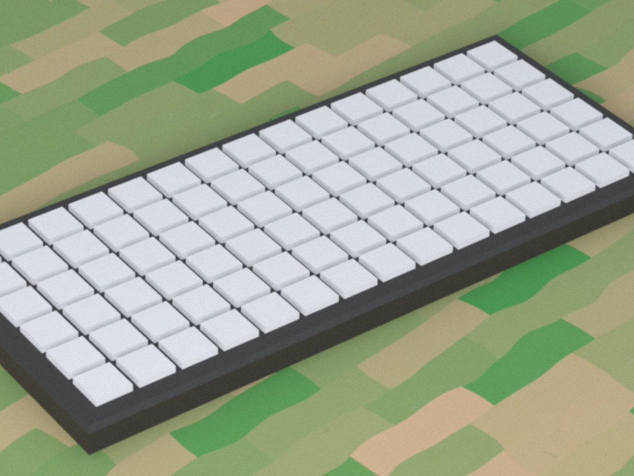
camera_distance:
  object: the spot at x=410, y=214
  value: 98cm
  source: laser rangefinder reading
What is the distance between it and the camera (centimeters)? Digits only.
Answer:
98
